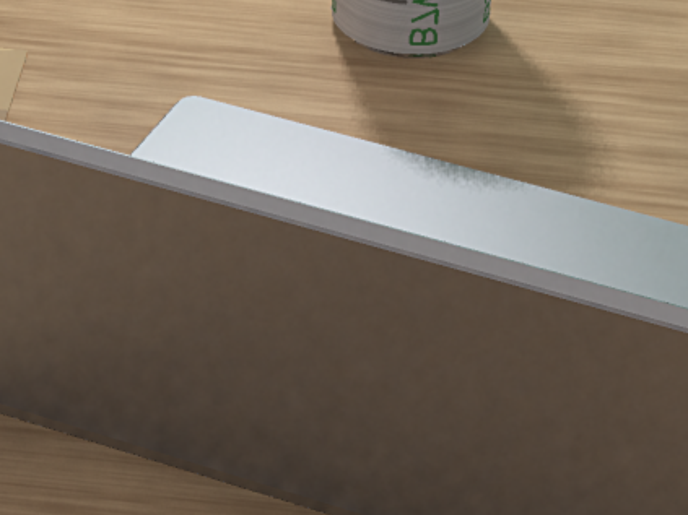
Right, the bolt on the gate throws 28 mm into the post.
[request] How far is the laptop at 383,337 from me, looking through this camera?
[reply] Estimated at 1072 mm.
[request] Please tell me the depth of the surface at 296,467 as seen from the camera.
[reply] About 1184 mm.
